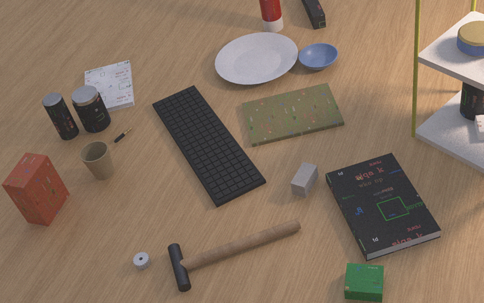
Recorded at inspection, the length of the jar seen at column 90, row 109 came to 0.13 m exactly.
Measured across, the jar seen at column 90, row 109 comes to 0.08 m.
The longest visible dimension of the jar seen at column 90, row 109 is 0.13 m.
